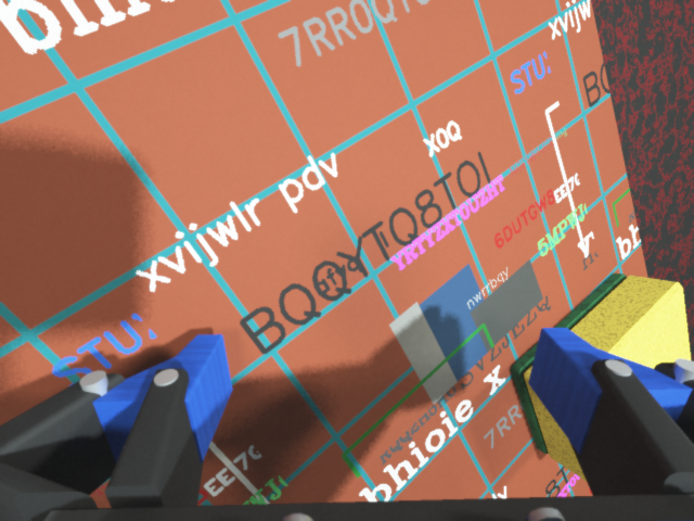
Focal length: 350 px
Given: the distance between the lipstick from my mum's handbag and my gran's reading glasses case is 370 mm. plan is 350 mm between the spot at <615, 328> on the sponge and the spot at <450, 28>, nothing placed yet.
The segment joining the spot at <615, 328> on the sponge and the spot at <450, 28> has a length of 143 mm.
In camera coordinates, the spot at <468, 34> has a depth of 127 mm.
